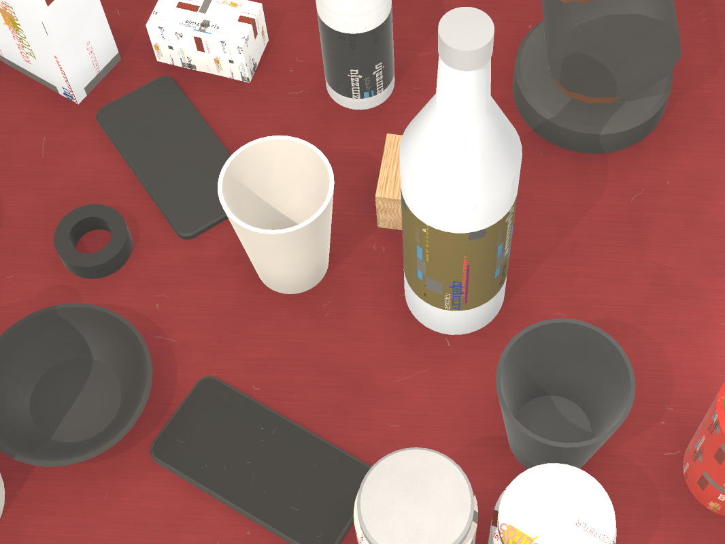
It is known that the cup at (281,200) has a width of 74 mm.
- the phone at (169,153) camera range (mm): 935
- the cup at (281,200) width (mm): 74
